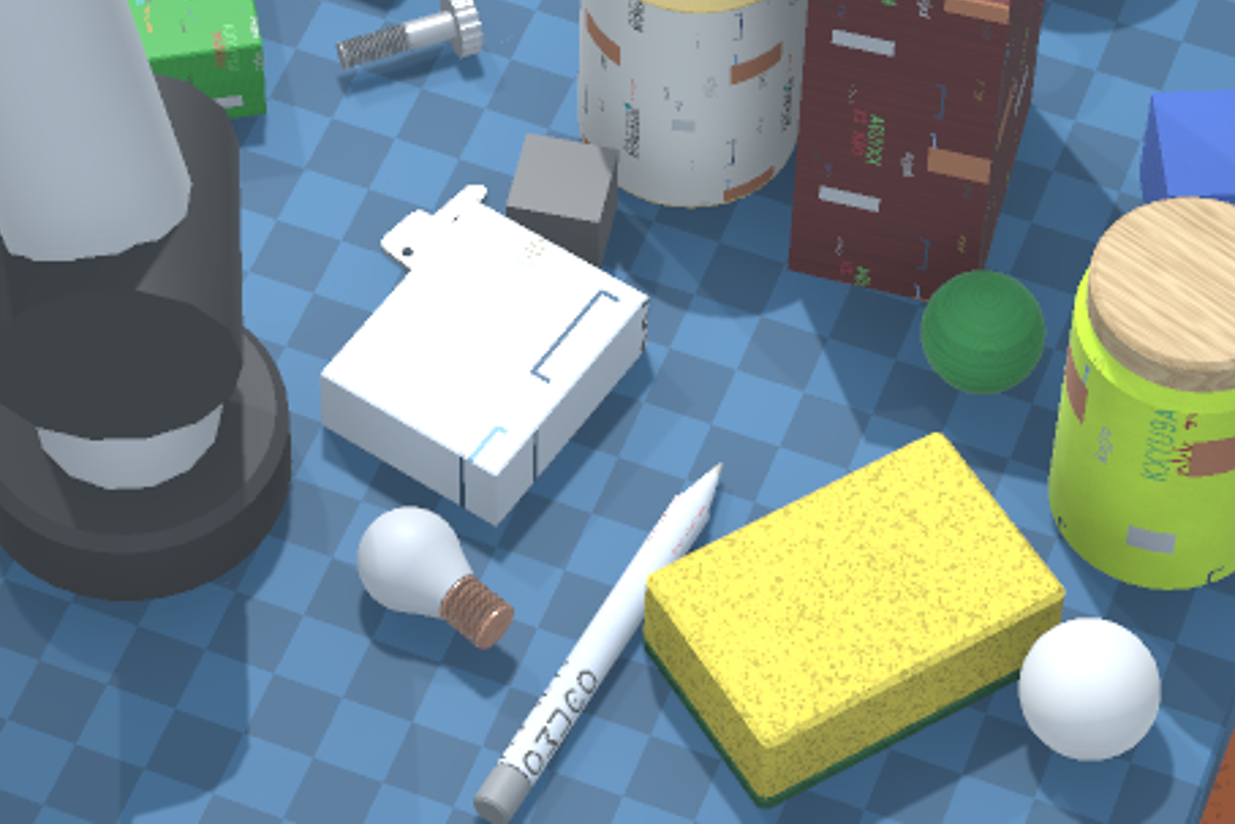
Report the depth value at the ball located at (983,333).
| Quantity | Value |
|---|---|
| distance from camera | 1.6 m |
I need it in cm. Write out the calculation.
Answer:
Depth ≈ 160.0 cm (as stated)
No estimate is needed, so the answer is 160.0 cm.
